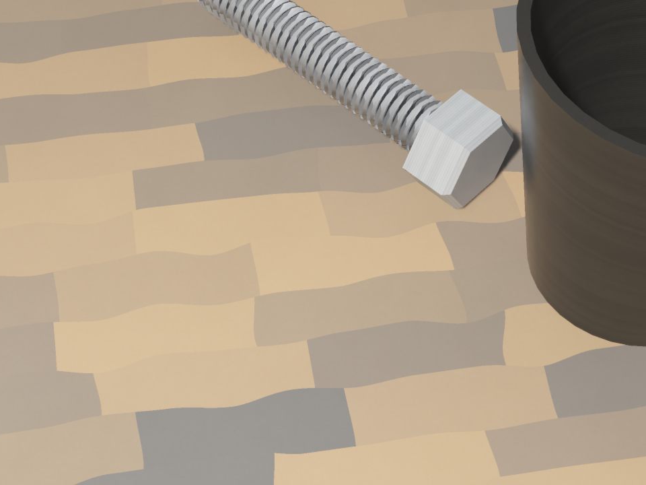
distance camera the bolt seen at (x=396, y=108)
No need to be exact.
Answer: About 37 cm
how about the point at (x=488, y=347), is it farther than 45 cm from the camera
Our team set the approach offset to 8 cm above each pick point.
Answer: No
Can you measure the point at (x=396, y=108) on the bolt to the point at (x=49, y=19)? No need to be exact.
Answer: About 11 cm
